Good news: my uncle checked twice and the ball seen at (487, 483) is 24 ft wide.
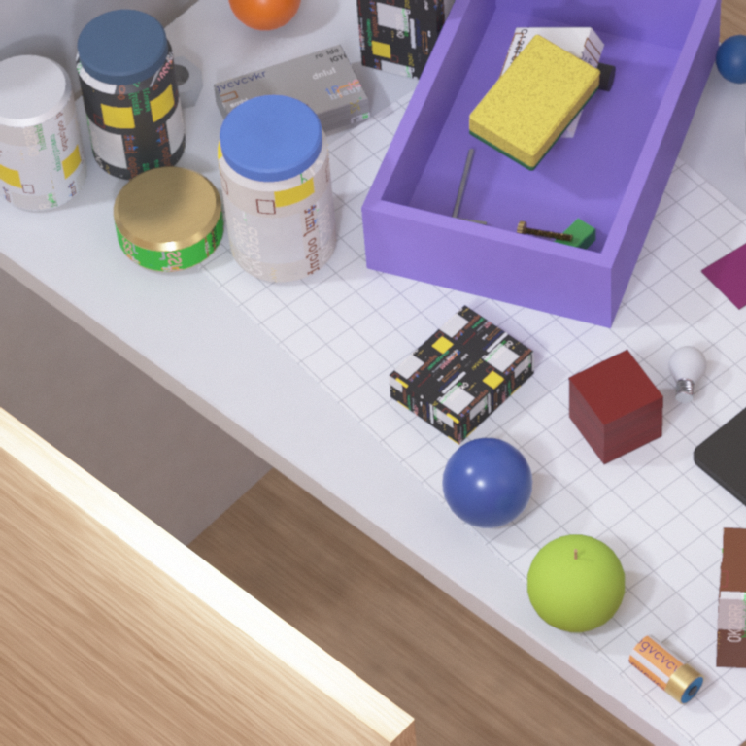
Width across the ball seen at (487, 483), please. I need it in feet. Roughly 0.2 ft. The 24 ft figure must have the wrong number or unit.
